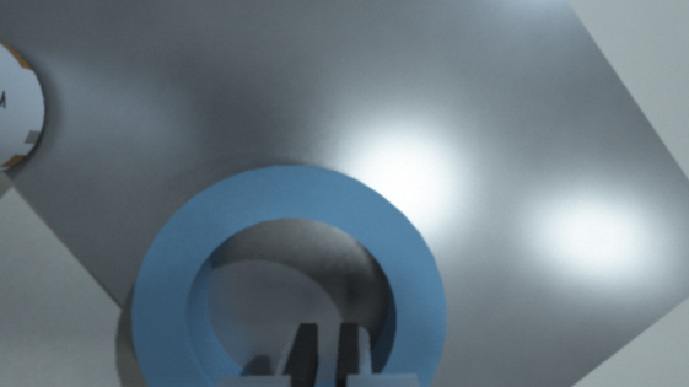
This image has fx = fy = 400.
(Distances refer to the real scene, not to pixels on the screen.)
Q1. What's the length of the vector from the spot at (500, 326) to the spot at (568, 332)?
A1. approx. 3 cm

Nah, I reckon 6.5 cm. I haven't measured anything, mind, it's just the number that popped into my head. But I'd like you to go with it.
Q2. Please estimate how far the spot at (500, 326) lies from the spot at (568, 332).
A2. approx. 3 cm

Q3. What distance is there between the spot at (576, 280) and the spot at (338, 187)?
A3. approx. 11.4 cm

